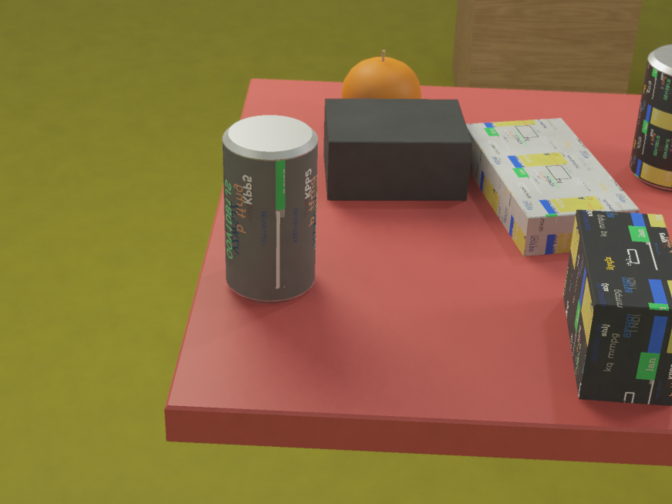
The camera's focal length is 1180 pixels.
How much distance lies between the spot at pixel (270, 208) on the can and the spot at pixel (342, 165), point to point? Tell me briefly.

Approximately 17.4 centimetres.

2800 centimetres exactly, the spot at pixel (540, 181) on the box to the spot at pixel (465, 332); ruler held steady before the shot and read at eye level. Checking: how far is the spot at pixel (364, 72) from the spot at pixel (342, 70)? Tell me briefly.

Just about 204.9 centimetres.

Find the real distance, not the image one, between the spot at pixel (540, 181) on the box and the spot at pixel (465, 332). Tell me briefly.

I think there's been a mix-up: it looks like 18.2 centimetres, not 2800 centimetres.

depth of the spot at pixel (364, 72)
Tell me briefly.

That's 106.3 centimetres.

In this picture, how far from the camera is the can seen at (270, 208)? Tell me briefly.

80.7 centimetres, roughly.

